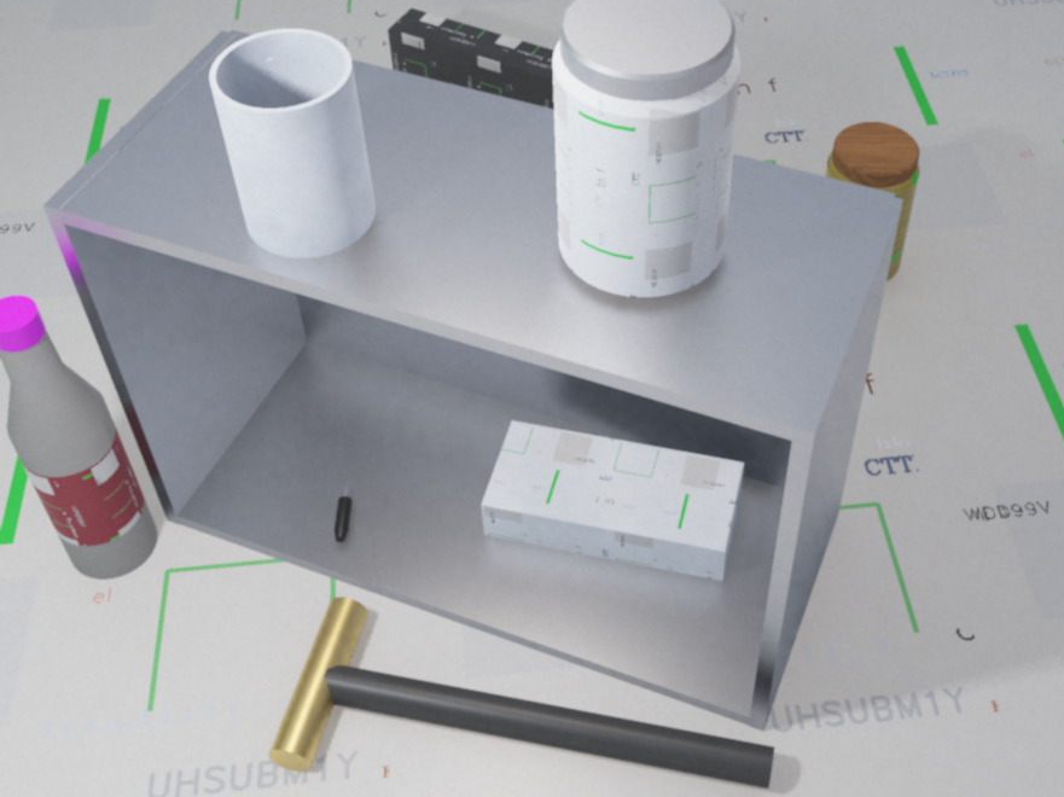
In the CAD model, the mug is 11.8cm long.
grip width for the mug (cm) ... 6.8
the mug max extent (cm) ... 11.8
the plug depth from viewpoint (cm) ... 95.7
